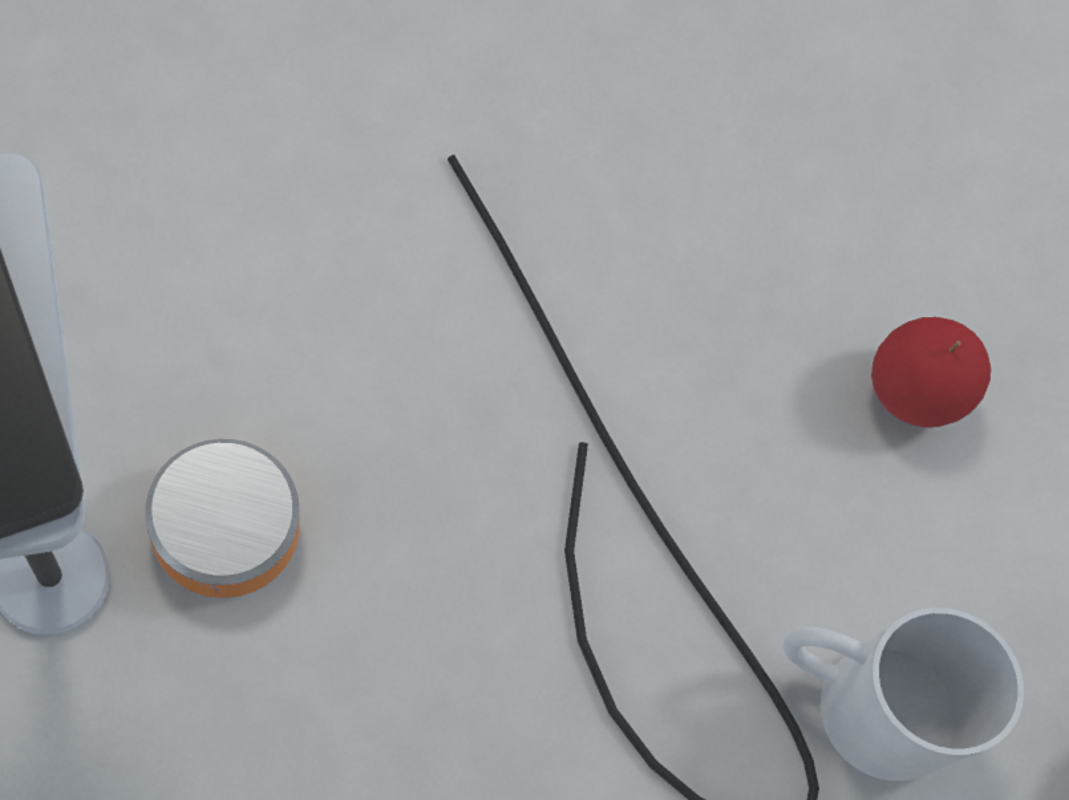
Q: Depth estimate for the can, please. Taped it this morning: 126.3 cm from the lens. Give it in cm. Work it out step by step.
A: Distance from the camera ≈ 126.3 cm (as stated)
So the depth is 126.3 cm.
